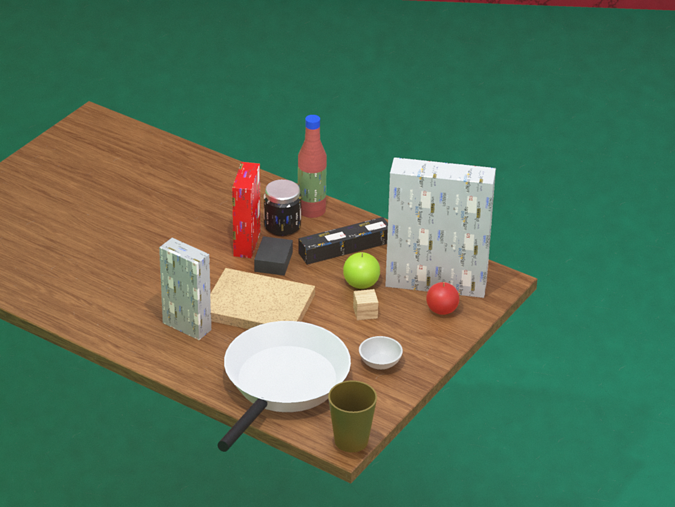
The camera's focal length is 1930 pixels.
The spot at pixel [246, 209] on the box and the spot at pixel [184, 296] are 0.28 metres apart.
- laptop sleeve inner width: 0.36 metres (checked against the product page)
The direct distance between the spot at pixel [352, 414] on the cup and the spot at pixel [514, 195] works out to 2.27 metres.
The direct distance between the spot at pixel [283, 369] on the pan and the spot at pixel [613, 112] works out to 2.56 metres.
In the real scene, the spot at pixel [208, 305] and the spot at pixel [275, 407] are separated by 0.28 metres, point to point.
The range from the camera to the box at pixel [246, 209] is 3.93 metres.
